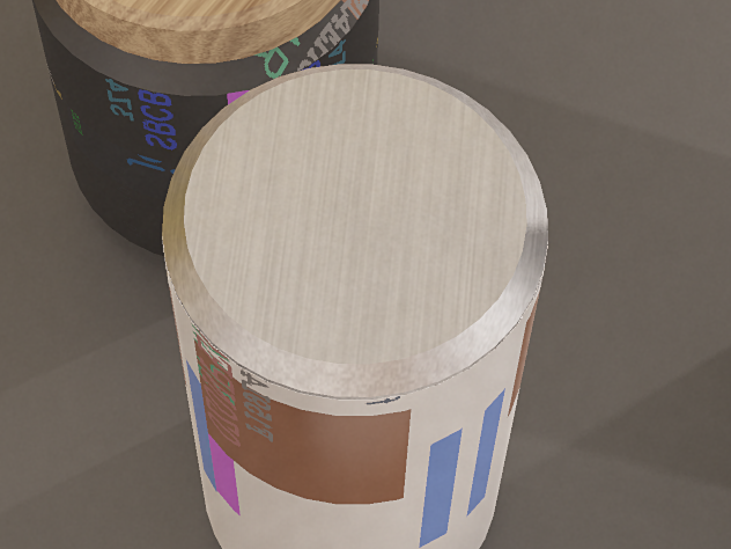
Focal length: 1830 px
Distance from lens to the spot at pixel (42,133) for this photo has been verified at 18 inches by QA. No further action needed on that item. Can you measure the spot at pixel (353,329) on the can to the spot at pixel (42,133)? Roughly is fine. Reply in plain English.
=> I get 7 inches.
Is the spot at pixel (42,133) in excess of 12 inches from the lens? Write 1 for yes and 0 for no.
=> 1
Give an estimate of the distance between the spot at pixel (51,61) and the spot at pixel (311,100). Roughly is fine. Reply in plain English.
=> 4 inches
